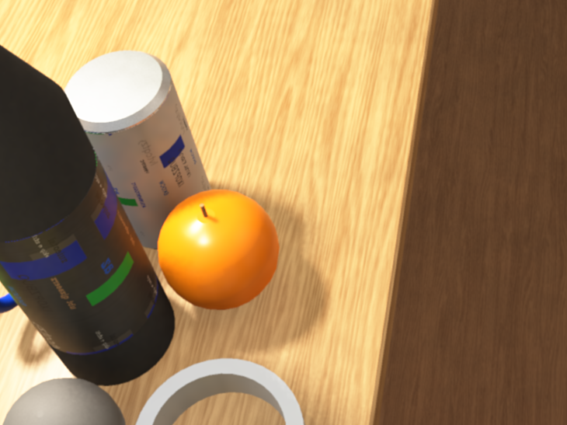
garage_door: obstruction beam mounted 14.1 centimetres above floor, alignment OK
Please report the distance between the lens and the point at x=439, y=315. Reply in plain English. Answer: The depth of the point at x=439, y=315 is 138.5 centimetres.
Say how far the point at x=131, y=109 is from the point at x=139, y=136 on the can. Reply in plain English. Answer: From the point at x=139, y=136 on the can to the point at x=131, y=109 it is 1.6 centimetres.
